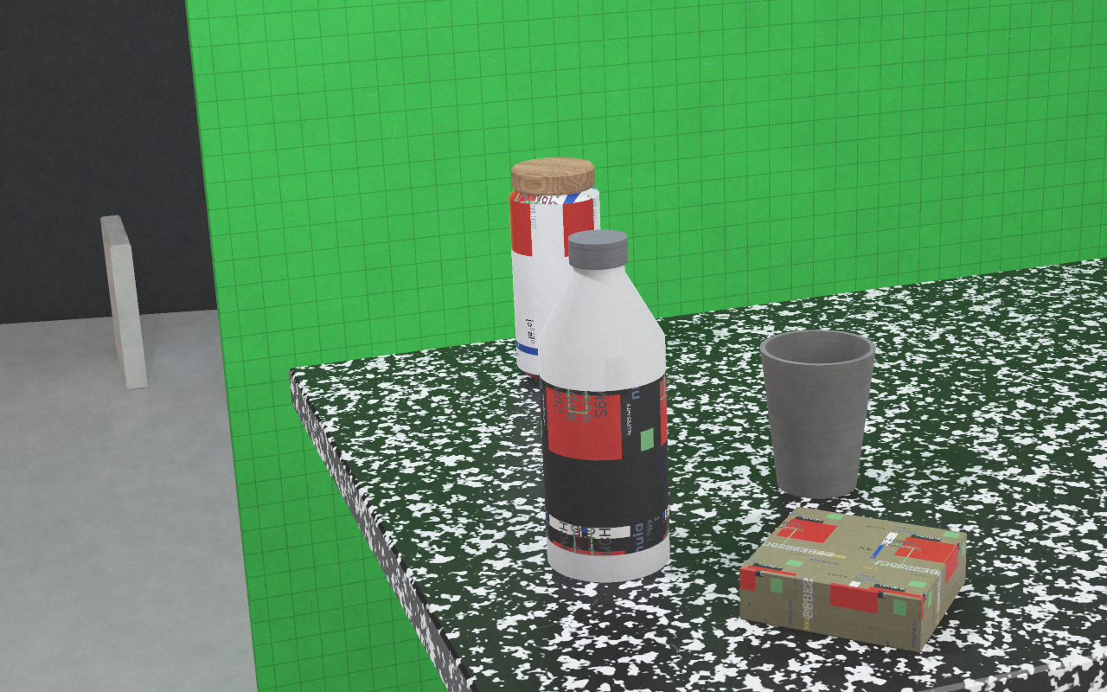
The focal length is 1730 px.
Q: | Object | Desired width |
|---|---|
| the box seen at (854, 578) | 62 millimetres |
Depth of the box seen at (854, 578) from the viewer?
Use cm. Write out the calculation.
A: True size ~ 10.4 cm
Opposite edges: (746, 562), (956, 595)
Size in pixels = sqrt((956 - 746)**2 + (595 - 562)**2) = 213 px
Depth = focal length * true size / size in pixels = 1730 * 10.4 / 213 = 84.5 cm
